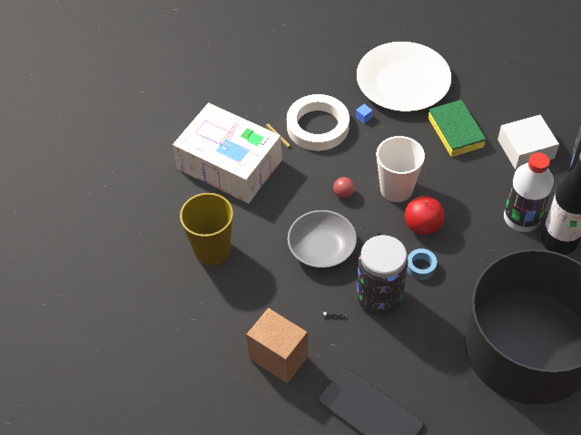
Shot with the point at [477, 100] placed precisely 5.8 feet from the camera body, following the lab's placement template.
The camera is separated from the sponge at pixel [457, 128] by 5.6 feet.
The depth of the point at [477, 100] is 5.8 feet.
